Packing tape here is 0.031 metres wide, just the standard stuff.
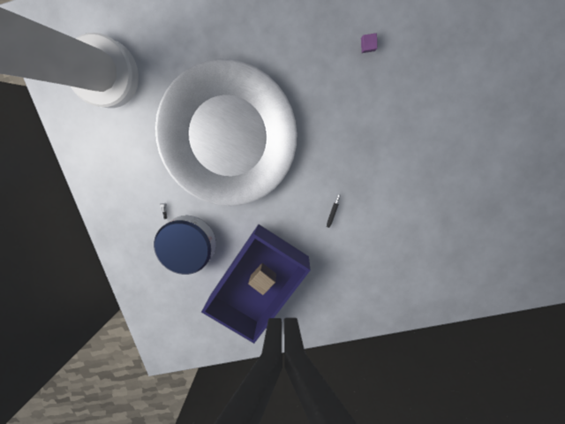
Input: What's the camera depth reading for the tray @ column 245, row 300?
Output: ~0.479 metres
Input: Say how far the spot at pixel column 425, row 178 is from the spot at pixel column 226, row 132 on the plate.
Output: ~0.291 metres
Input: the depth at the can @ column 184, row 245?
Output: ~0.424 metres
